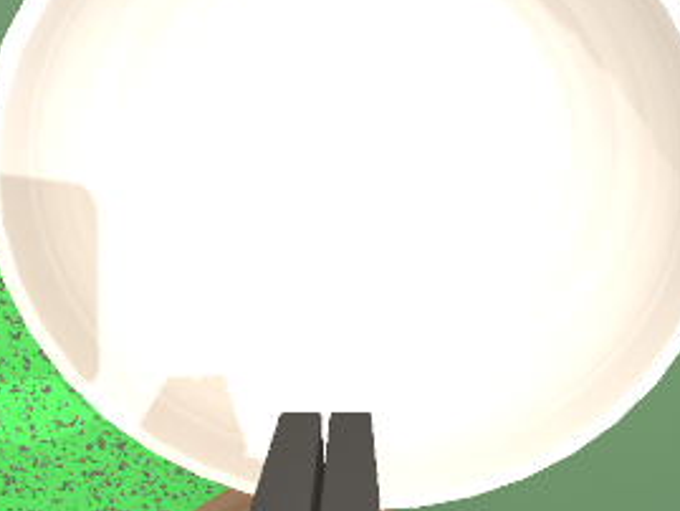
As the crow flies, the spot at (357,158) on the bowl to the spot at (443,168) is 19 mm.
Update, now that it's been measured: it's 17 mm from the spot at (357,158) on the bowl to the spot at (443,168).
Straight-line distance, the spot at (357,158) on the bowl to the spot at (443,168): 17 mm.
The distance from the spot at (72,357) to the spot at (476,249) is 81 mm.
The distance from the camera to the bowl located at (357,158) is 189 mm.
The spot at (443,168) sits 189 mm from the camera.
